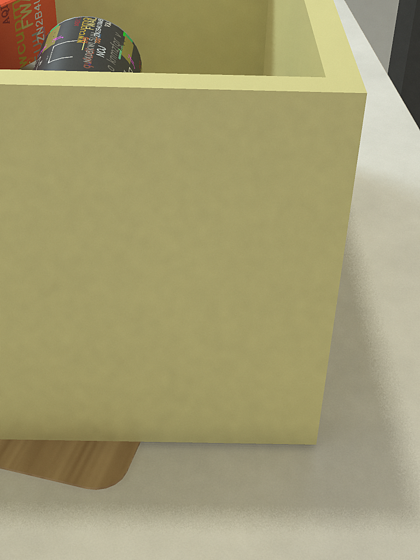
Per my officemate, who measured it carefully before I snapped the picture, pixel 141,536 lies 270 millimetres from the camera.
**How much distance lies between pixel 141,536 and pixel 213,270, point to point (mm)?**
88 millimetres

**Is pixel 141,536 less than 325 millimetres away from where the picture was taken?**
yep

